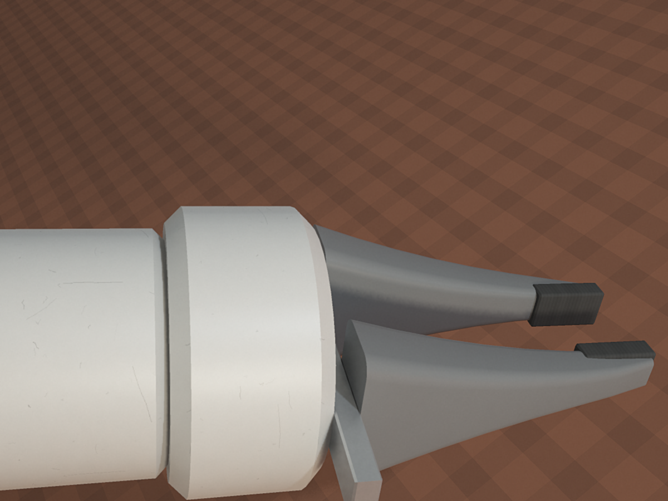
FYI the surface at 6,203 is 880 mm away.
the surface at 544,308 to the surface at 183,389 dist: 158 mm
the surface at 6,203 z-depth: 880 mm
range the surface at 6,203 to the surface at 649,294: 685 mm
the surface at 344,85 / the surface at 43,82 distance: 515 mm
